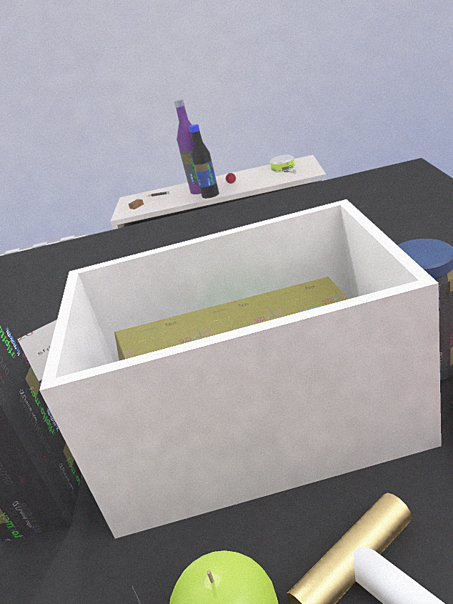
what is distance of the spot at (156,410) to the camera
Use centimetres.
approx. 41.1 cm
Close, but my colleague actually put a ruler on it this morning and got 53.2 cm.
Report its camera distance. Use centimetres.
53.2 cm
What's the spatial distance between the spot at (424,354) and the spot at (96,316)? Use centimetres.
approx. 43.4 cm
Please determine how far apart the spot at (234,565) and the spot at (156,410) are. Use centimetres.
approx. 15.8 cm
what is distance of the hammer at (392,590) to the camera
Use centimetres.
approx. 46.1 cm
